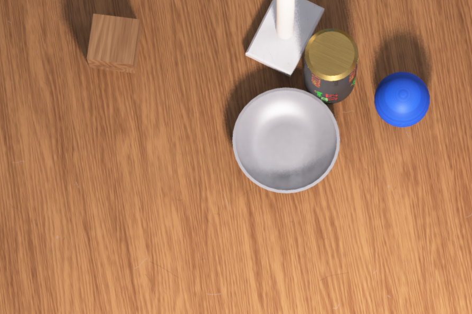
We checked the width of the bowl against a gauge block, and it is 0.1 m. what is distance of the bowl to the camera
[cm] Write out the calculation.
Real span ≈ 10.0 cm (your figure)
Endpoints: (248, 103), (323, 178)
Span in the image = √((323 - 248)² + (178 - 103)²) = 106 px
Focal length ≈ 2870 px
Distance from the camera = focal length × real span / span in the image = 2870 × 10.0 / 106 = 270.8 cm
